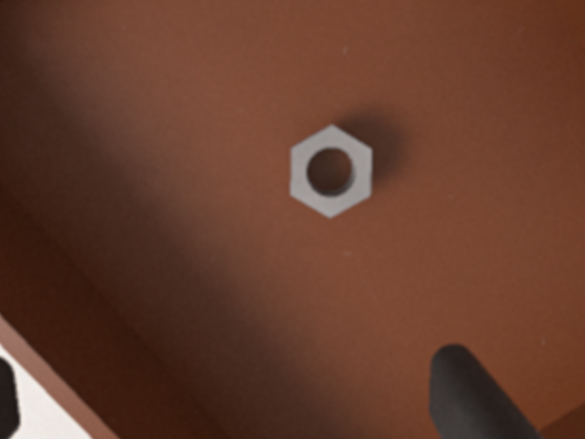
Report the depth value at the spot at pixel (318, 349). 247 millimeters
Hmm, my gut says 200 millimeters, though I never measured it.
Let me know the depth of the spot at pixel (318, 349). 247 millimeters
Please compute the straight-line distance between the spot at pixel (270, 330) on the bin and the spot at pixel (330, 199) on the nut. 72 millimeters
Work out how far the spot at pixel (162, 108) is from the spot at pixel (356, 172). 86 millimeters
